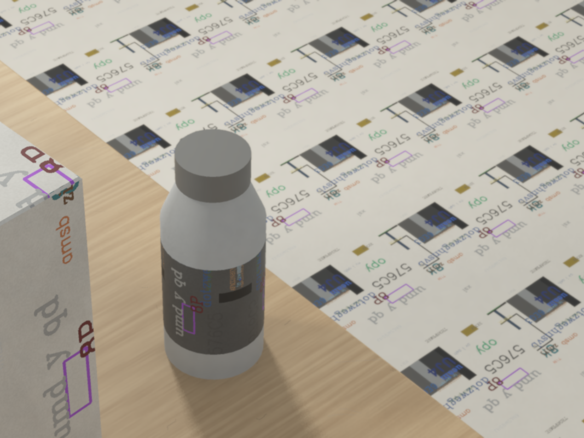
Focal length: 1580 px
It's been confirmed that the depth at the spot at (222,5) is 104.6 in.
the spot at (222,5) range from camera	104.6 in.
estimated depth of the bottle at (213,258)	32.6 in.
